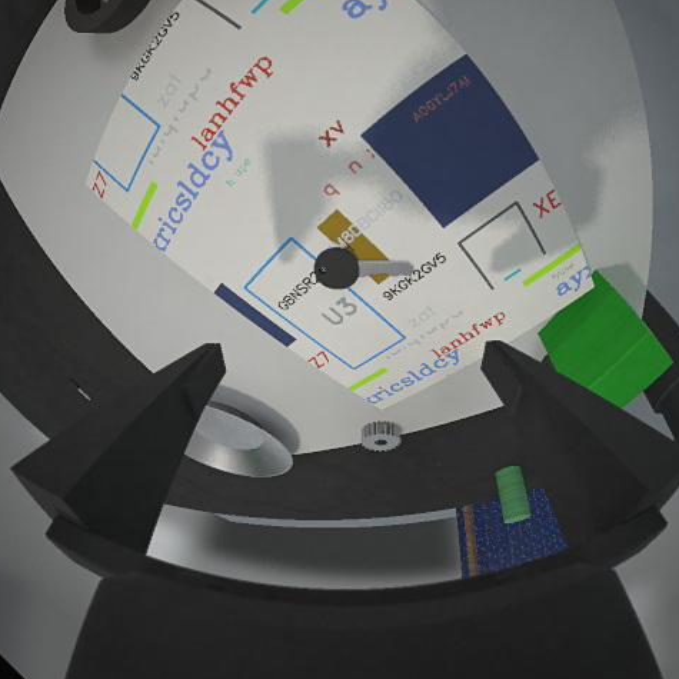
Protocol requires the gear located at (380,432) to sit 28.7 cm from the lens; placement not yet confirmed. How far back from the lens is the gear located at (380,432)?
~24.8 cm
